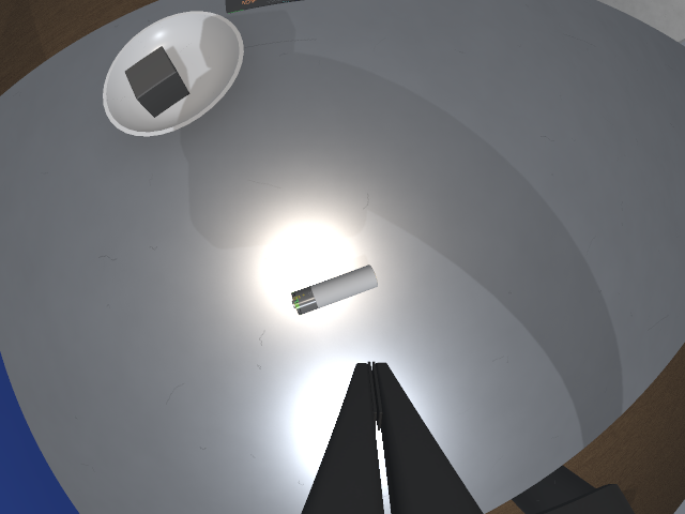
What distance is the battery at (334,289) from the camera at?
179 mm.

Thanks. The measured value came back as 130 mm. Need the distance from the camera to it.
130 mm.

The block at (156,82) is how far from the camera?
107 mm.

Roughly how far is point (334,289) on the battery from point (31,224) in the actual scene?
182 mm.

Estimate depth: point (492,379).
150 mm.

